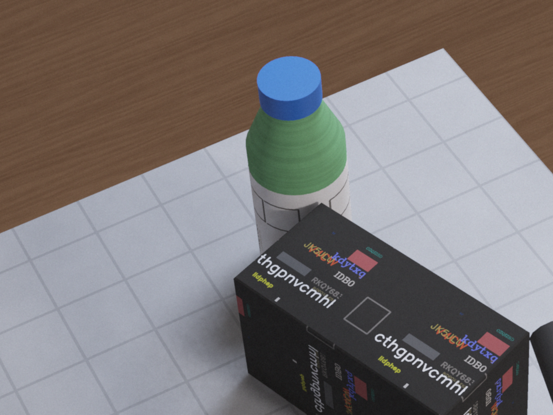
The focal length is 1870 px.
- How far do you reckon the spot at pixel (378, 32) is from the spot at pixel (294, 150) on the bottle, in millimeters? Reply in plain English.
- Roughly 1203 mm in a straight line.
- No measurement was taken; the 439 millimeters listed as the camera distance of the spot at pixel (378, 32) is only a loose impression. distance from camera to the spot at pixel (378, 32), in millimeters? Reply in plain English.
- I'd say 2070 mm.
